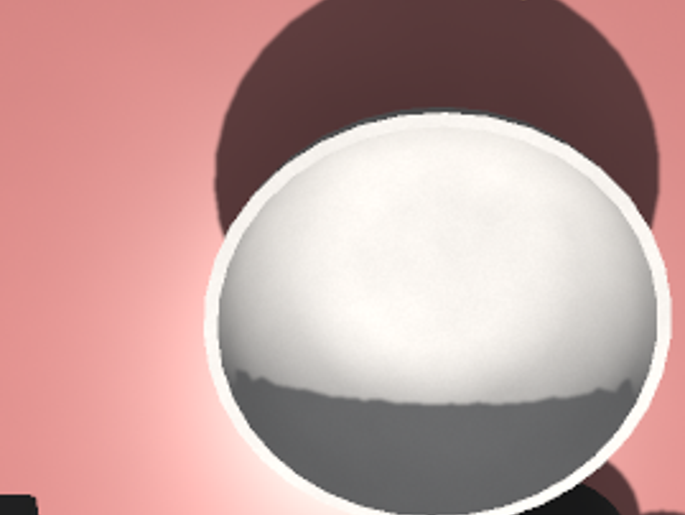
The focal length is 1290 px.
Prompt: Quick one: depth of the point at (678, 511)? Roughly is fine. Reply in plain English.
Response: 0.34 meters from the camera.

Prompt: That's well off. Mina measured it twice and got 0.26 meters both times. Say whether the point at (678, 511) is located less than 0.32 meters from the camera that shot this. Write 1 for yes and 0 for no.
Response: 1

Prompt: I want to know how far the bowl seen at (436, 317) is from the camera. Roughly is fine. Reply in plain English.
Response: 0.24 meters.

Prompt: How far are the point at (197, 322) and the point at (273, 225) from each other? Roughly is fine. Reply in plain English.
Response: 0.03 meters

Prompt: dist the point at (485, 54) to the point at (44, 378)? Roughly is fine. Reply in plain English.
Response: Straight line: 0.1 meters.

